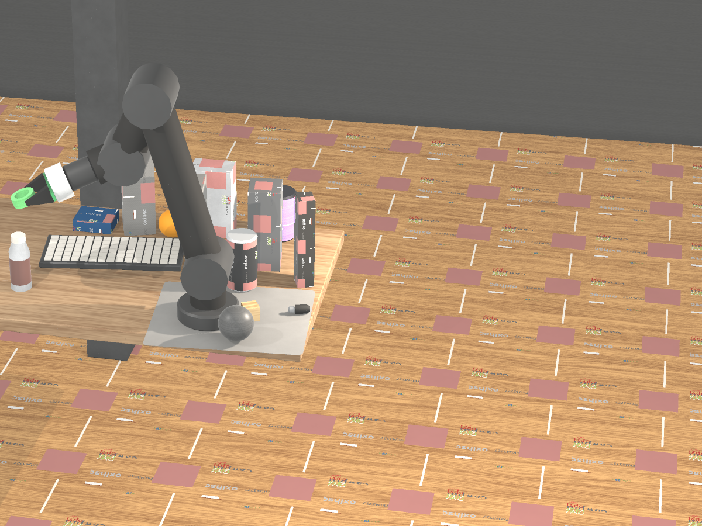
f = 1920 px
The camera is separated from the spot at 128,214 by 4.21 metres.
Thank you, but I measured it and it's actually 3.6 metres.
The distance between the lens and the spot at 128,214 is 3.6 metres.
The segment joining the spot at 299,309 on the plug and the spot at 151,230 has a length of 0.41 metres.
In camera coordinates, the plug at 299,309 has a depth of 3.37 metres.
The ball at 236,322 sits 3.25 metres from the camera.
